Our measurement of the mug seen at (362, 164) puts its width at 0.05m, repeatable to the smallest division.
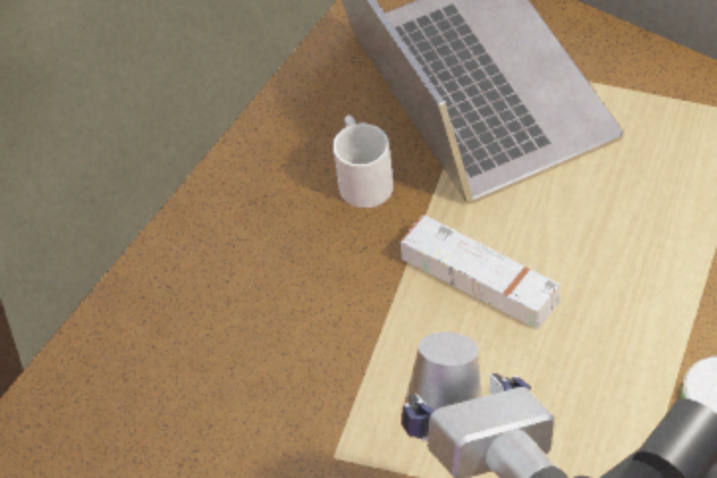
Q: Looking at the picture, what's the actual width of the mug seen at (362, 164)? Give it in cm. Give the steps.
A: True size = 5.0 cm (as stated)
No estimate is needed, so the answer is 5.0 cm.
